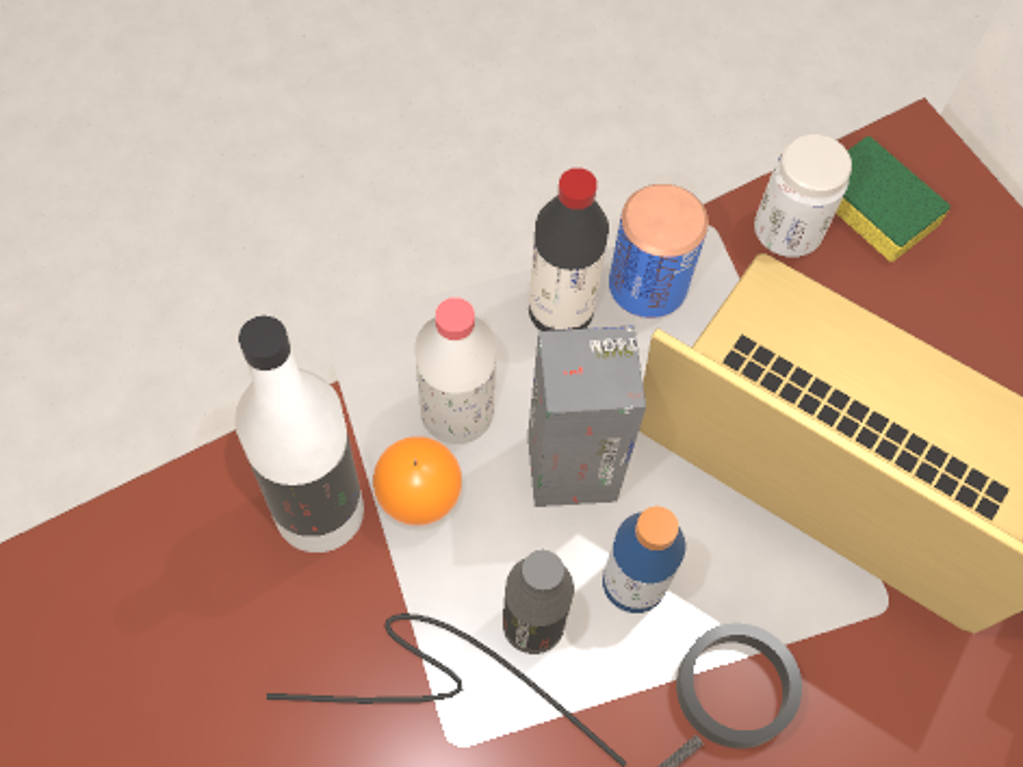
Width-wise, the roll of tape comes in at 93 millimetres.
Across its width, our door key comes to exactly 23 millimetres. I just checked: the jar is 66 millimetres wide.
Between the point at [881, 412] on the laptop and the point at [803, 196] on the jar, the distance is 221 millimetres.
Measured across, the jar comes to 66 millimetres.
